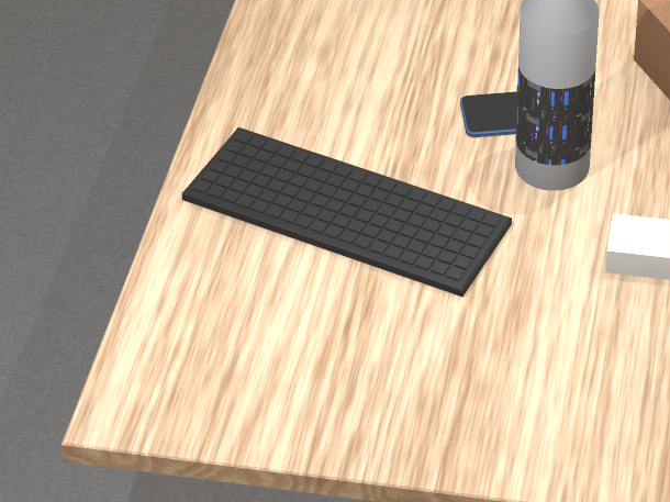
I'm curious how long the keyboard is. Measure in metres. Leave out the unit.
0.36
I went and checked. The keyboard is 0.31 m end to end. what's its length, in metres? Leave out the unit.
0.31
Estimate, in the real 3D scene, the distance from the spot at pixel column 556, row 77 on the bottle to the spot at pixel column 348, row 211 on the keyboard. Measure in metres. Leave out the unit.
0.25
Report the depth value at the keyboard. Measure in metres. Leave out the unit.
2.2
